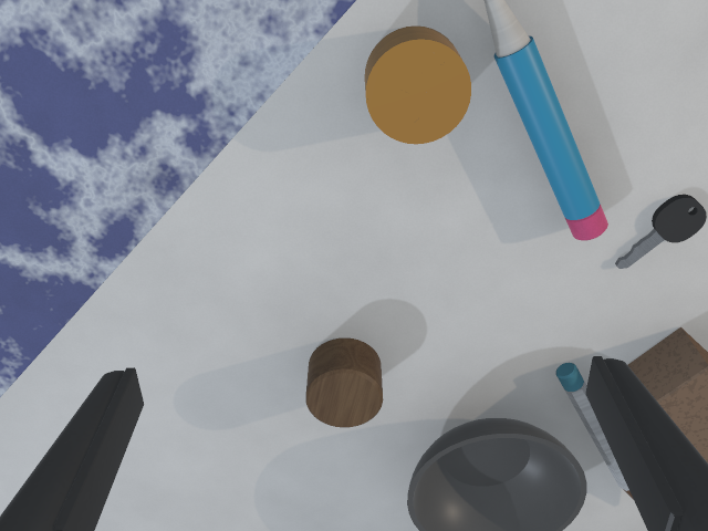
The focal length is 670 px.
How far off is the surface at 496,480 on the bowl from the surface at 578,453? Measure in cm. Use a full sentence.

Measured point to point, the surface at 496,480 on the bowl and the surface at 578,453 are 4.7 cm apart.

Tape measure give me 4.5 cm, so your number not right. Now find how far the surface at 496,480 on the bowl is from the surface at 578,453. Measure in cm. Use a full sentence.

Taking depth into account, the surface at 496,480 on the bowl and the surface at 578,453 are 4.5 cm apart.

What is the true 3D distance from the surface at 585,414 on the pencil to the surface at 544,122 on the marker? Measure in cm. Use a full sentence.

Measured point to point, the surface at 585,414 on the pencil and the surface at 544,122 on the marker are 15.3 cm apart.

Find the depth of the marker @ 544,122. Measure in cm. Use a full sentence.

Seen from the camera, the marker @ 544,122 lies at a depth of 24.2 cm.

